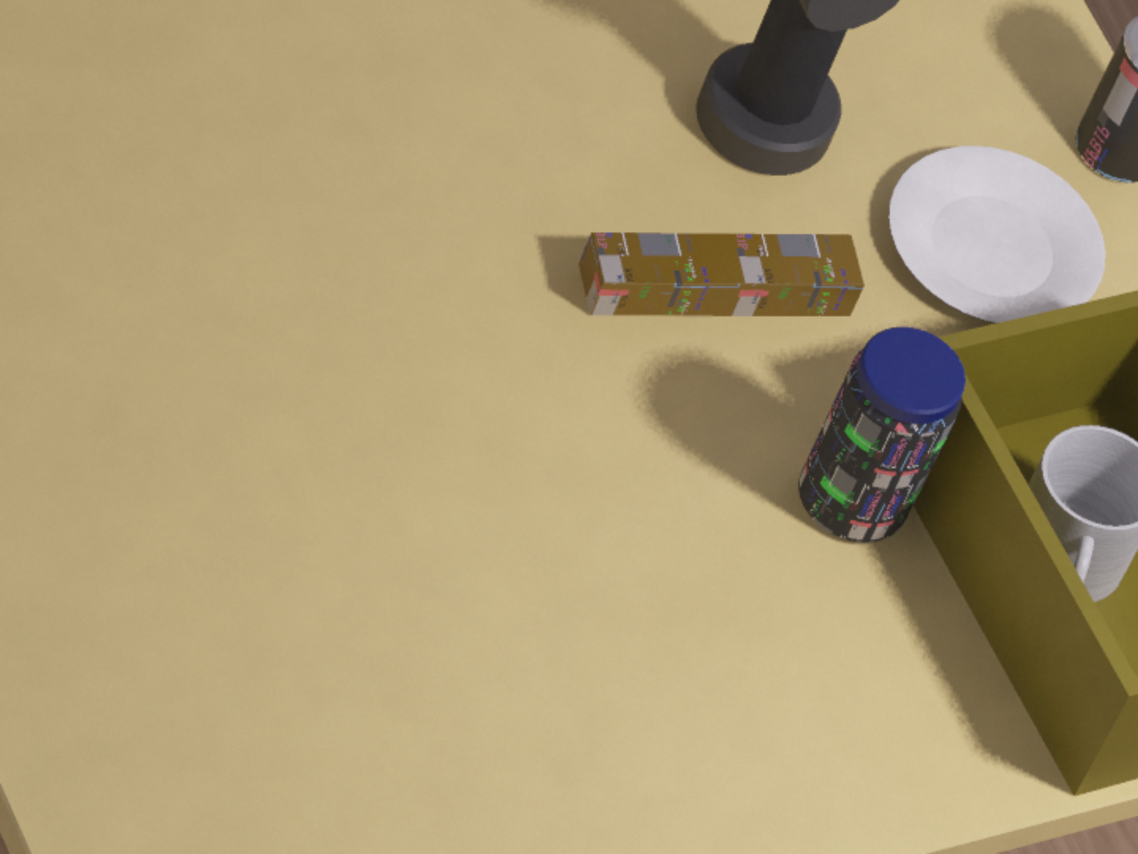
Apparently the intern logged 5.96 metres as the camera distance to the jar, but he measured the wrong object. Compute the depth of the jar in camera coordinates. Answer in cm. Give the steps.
Actual size ≈ 7.7 cm
Edges: (831, 409), (934, 459)
Size in the image = √((934 − 831)² + (459 − 409)²) = 114 px
Focal length ≈ 6620 px
Distance = focal length × actual size / size in the image = 6620 × 7.7 / 114 = 447.1 cm
